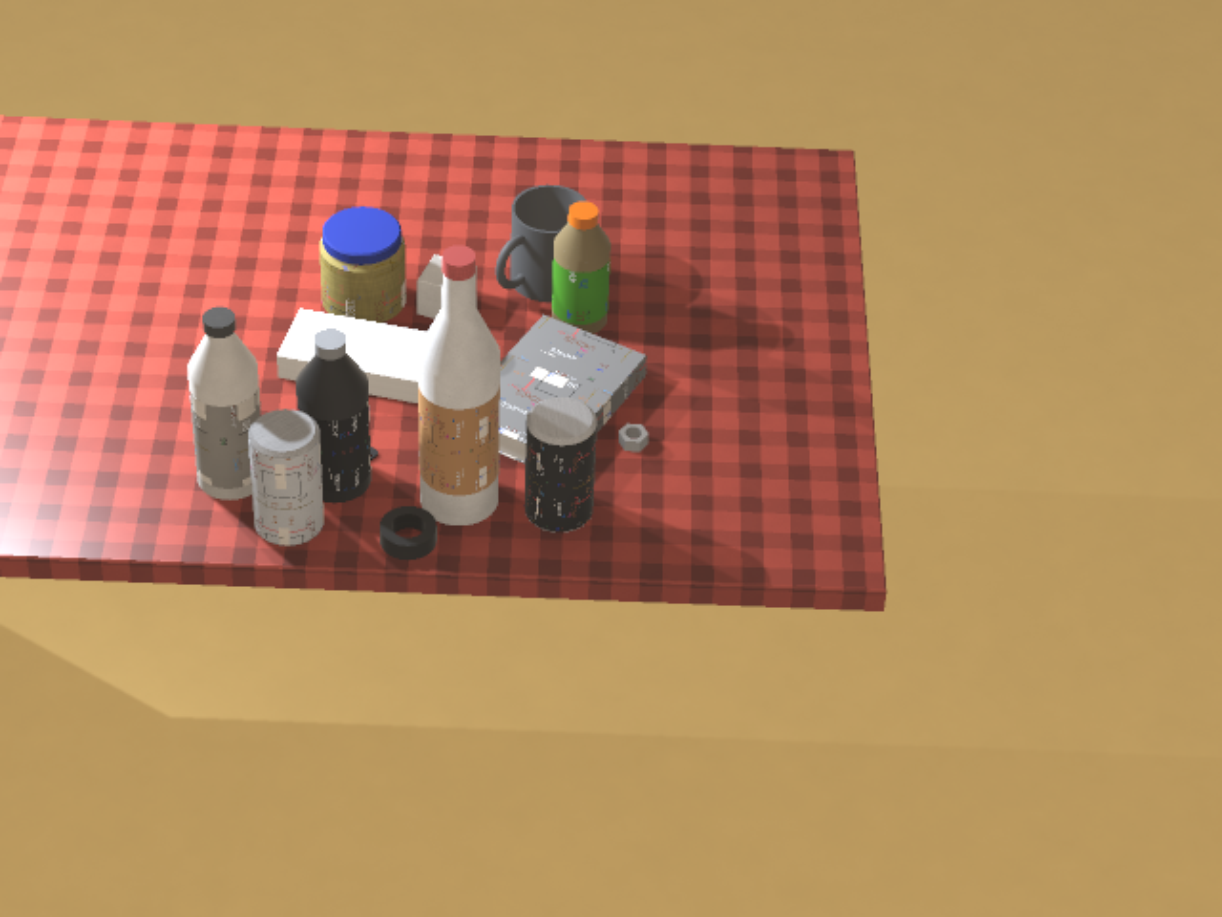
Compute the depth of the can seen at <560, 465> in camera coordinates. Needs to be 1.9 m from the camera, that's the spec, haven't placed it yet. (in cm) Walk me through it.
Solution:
True size ~ 13.2 cm
Edges: (556, 532), (562, 398)
Size in the image = sqrt((562 - 556)**2 + (532 - 398)**2) = 134 px
Focal length ~ 2790 px
Distance from the camera = focal length * true size / size in the image = 2790 * 13.2 / 134 = 274.8 cm
